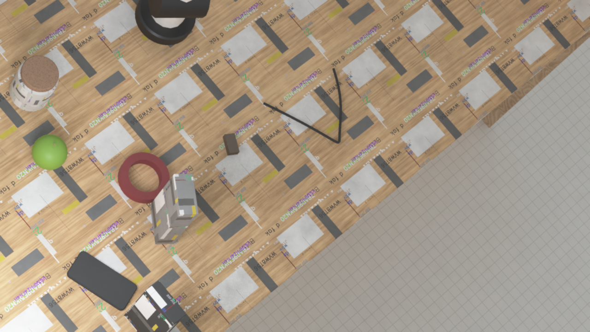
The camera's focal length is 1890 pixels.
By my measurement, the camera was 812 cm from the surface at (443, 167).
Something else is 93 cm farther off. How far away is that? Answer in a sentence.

That comes to 905 cm.

